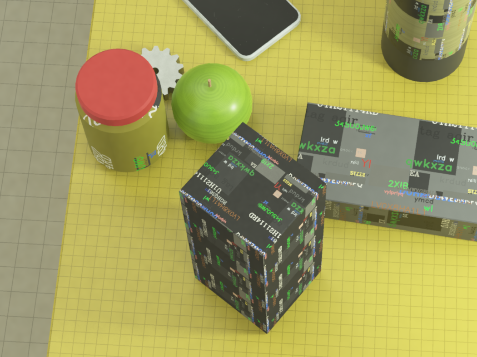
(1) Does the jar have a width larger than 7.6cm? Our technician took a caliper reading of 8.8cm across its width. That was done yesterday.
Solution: yes
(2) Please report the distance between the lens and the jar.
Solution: The camera sees the jar at a depth of 138.5cm.
